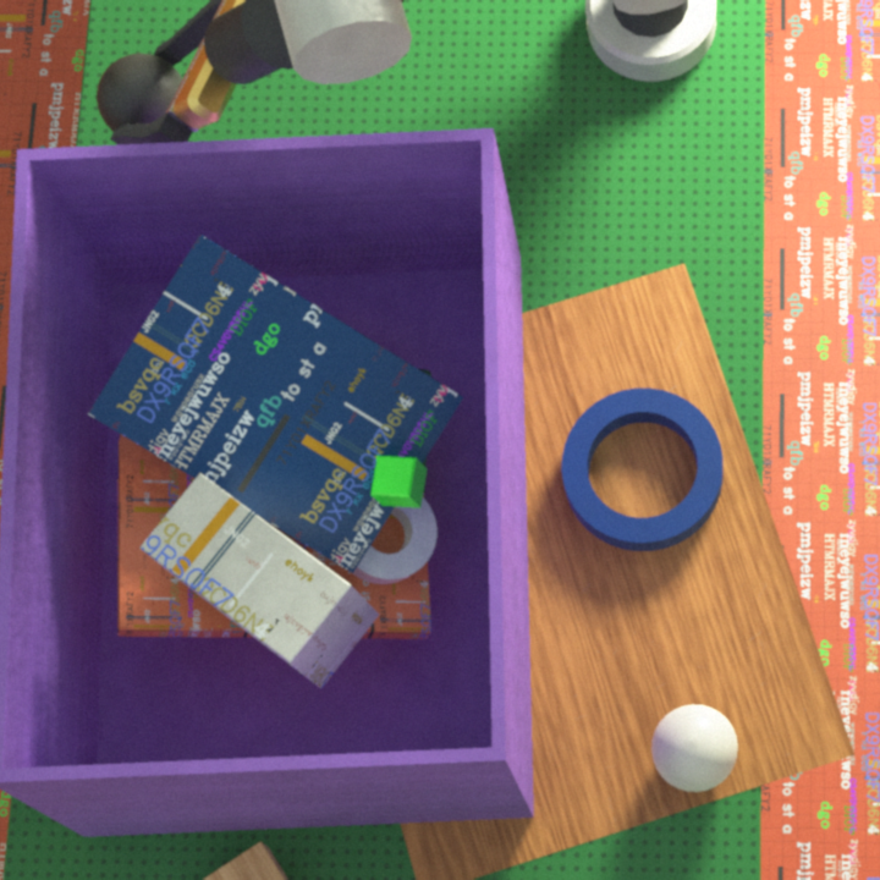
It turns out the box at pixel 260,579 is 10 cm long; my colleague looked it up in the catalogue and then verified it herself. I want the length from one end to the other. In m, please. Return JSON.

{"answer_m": 0.1}

